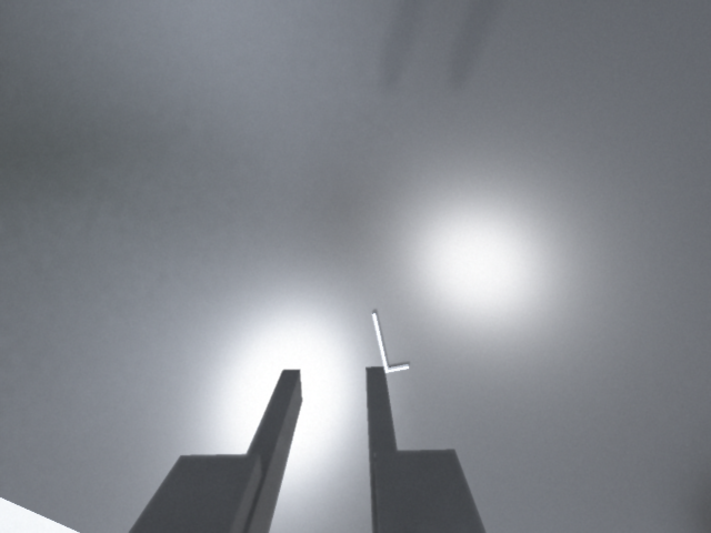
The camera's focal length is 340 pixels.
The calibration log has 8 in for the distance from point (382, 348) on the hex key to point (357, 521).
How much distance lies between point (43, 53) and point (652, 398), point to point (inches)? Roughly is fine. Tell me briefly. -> Straight-line distance, point (43, 53) to point (652, 398): 22 in.
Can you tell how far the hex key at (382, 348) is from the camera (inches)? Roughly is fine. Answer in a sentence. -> The hex key at (382, 348) has a depth from the camera of 12 in.
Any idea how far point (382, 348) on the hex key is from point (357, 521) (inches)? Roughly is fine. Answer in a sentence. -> As the crow flies, point (382, 348) on the hex key to point (357, 521) is 8 in.
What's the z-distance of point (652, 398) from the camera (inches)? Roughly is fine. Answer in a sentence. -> The distance between the lens and point (652, 398) is 12 in.
